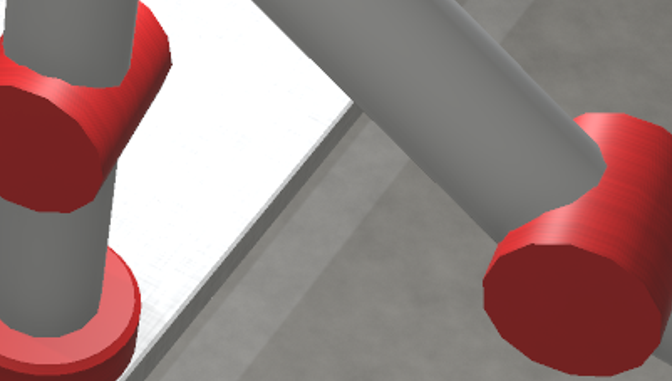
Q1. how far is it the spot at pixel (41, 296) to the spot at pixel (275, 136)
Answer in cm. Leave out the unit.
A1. 24.6

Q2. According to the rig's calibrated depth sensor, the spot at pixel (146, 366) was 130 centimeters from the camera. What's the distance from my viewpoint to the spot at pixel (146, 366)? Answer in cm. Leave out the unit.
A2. 130

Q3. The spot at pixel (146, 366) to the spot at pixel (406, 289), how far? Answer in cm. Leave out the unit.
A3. 130.7

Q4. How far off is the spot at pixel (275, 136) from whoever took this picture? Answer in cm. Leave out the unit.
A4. 141.3

